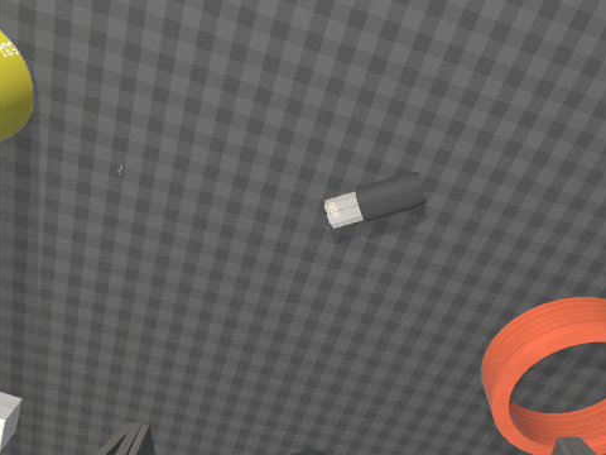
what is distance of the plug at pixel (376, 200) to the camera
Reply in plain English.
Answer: It's 206 mm away.
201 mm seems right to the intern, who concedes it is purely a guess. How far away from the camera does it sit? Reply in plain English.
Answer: The camera is 206 mm from the plug at pixel (376, 200).
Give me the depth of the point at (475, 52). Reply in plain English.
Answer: Roughly 186 mm.
